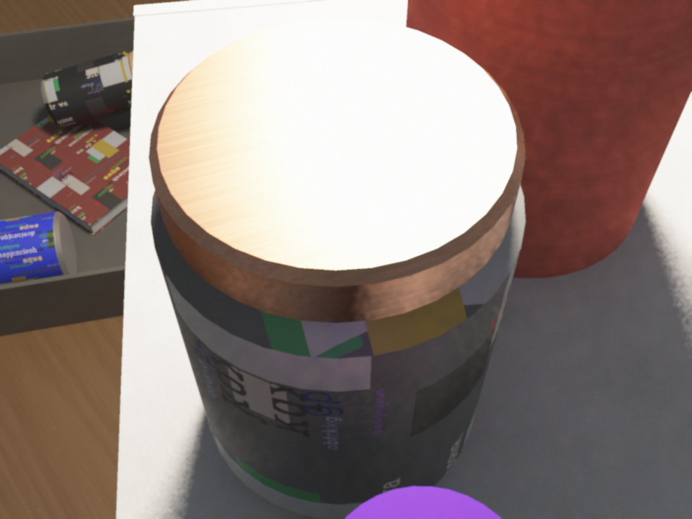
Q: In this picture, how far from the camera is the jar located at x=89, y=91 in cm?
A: 91.5
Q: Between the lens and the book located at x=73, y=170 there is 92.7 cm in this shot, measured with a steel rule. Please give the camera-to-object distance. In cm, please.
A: 92.7
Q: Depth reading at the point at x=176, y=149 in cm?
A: 14.9
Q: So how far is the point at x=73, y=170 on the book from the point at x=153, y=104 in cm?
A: 65.4
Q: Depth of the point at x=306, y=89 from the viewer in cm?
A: 16
